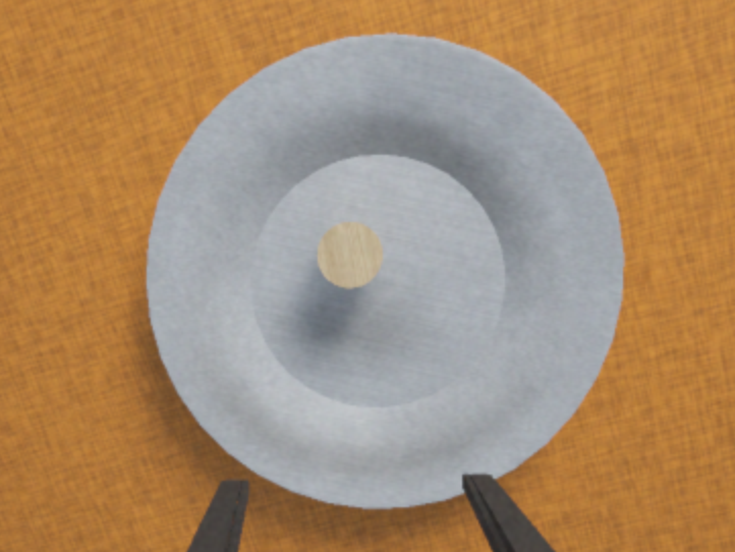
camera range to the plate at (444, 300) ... 23.3 centimeters.
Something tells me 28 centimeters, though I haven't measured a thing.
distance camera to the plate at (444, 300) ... 23.3 centimeters.
